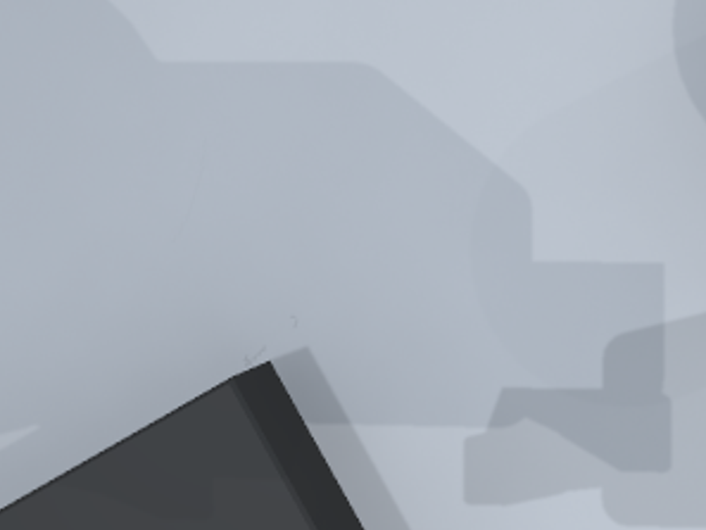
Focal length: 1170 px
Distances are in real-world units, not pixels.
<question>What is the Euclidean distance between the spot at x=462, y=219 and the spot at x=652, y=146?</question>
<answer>0.039 meters or so.</answer>
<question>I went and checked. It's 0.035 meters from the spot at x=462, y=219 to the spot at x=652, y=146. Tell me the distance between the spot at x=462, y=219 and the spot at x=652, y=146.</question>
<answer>0.035 meters</answer>
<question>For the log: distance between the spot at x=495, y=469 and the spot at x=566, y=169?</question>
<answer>0.053 meters</answer>
